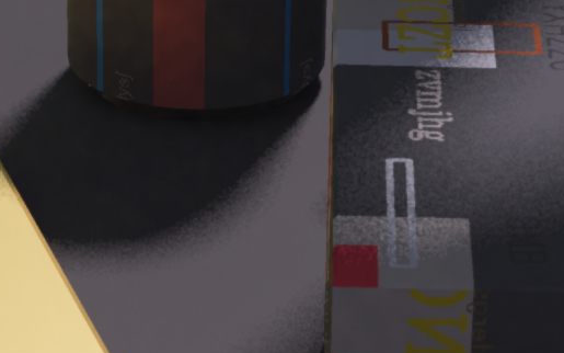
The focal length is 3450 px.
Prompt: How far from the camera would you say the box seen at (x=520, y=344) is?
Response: 59.6 cm.

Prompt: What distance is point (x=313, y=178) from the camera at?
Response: 81.9 cm.

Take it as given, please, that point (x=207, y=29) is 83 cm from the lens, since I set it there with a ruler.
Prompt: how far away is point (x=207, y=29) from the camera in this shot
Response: 83 cm.

